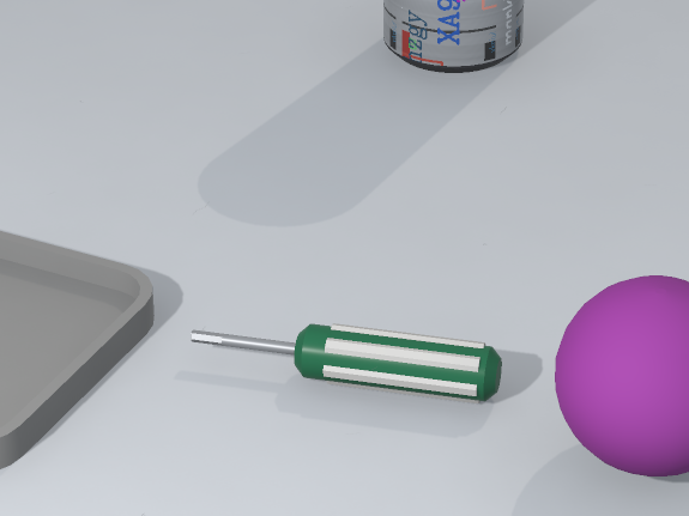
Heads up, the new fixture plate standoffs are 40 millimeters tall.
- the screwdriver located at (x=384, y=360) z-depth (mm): 726
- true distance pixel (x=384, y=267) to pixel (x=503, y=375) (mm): 72
